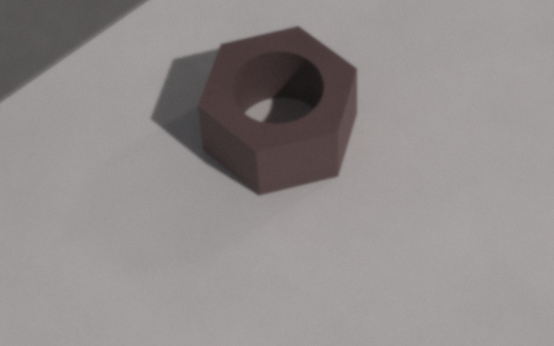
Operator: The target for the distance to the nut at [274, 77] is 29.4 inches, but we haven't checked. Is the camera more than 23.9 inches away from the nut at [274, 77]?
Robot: no
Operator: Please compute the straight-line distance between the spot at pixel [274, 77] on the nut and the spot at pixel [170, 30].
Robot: 1.6 inches
